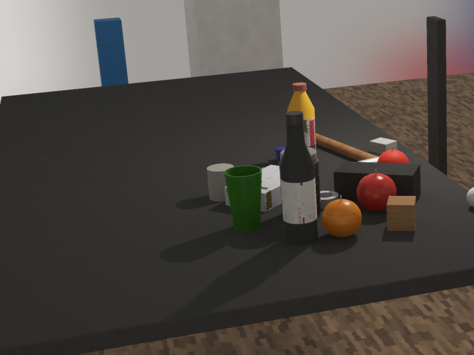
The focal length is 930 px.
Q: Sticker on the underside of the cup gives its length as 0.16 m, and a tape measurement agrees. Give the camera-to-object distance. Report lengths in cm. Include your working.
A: True size ≈ 16.0 cm (given)
Endpoints: (243, 166), (243, 231)
Size in the image = 231 - 166 = 65 px
Depth = focal length × true size / size in the image = 930 × 16.0 / 65 = 228.9 cm
